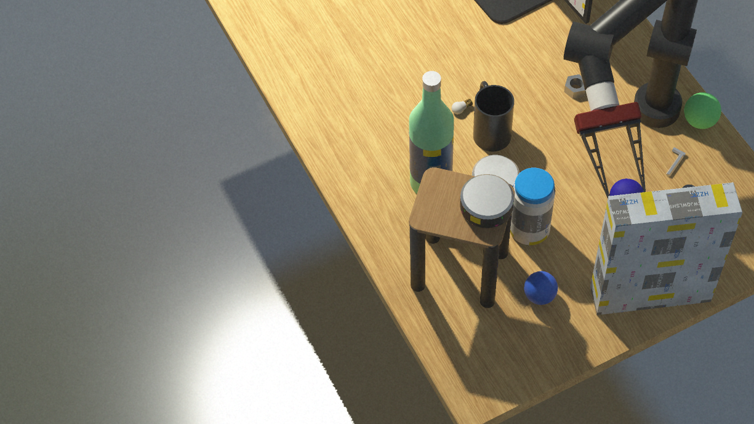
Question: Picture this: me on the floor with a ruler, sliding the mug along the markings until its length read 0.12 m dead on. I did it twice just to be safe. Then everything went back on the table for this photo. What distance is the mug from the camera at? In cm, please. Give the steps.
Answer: True size ~ 12.0 cm (as stated)
Edges: (490, 151), (495, 85)
Apparent size = sqrt((495 - 490)**2 + (151 - 85)**2) = 66 px
Focal length ~ 1400 px
Depth = focal length * true size / apparent size = 1400 * 12.0 / 66 = 254.5 cm
